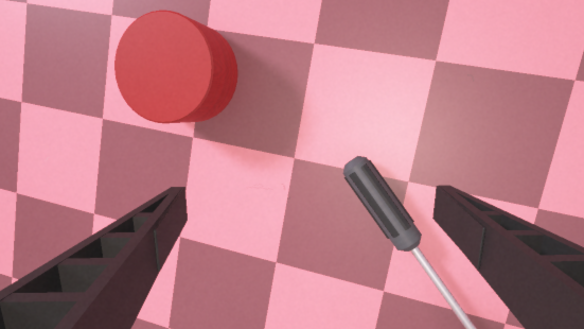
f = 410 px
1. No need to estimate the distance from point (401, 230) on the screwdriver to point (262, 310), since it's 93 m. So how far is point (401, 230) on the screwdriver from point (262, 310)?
It looks closer to 93 millimeters, so I'd double-check that 93 m.
